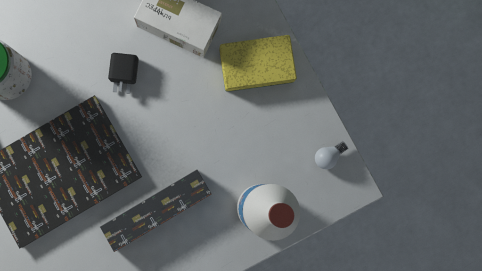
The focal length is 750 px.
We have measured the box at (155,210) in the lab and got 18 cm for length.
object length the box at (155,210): 18 cm
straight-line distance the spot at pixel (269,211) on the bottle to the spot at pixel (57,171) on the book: 42.6 cm
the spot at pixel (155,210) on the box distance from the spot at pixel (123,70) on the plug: 23.4 cm
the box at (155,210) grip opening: 4.6 cm
